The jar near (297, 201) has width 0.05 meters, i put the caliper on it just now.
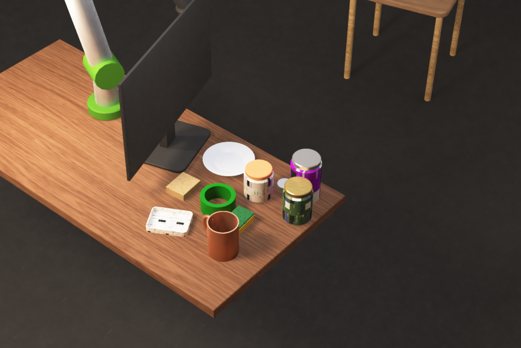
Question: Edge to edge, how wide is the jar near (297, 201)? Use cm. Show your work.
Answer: Physical size = 5.0 cm (as stated)
So the width is 5.0 cm.
